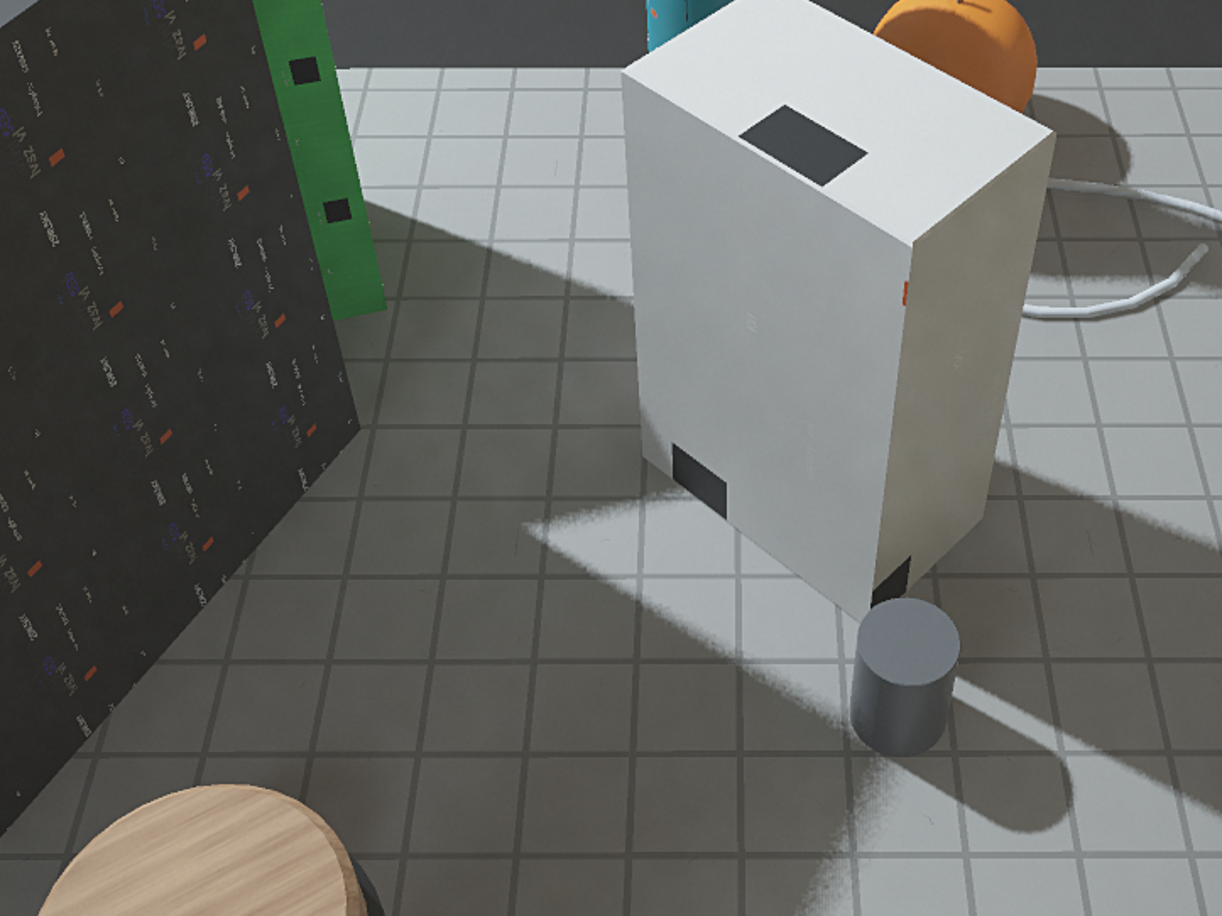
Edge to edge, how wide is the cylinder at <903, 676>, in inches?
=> 1.1 inches.
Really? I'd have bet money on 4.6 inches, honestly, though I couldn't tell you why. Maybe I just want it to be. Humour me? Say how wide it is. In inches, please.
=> 1.1 inches.
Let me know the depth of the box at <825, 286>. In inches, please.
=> 16.2 inches.
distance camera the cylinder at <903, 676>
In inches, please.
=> 17.2 inches.
